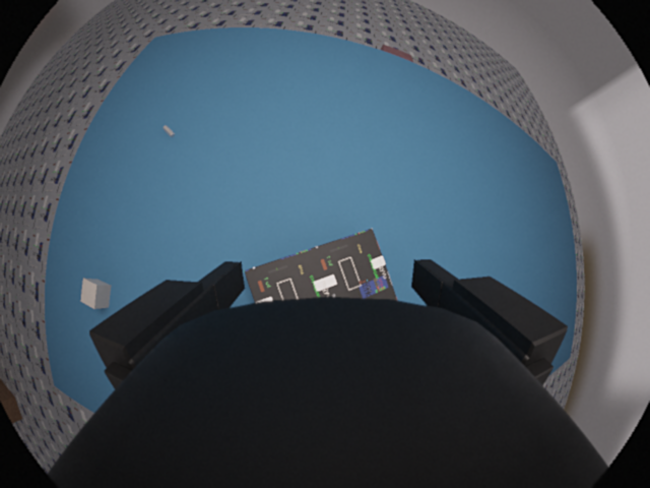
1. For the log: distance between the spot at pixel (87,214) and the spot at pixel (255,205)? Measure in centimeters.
30.5
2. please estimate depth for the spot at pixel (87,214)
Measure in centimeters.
21.7
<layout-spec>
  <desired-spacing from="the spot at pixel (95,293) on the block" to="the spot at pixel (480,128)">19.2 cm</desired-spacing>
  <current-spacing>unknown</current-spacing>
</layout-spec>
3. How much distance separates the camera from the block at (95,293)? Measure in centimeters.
18.1
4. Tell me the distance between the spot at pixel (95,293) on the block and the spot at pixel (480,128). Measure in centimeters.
83.7
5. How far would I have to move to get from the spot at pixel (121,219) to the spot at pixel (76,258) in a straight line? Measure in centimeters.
12.3
